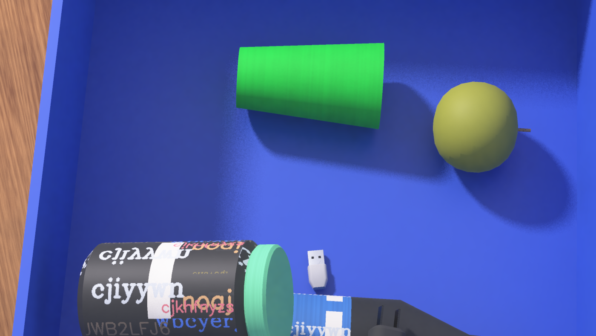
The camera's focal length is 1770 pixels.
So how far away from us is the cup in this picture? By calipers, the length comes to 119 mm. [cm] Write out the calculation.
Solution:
Actual size = 11.9 cm (your figure)
Edges: (237, 77), (382, 86)
Apparent size = √((382 − 237)² + (86 − 77)²) = 145 px
Distance = focal length × actual size / apparent size = 1770 × 11.9 / 145 = 145.3 cm
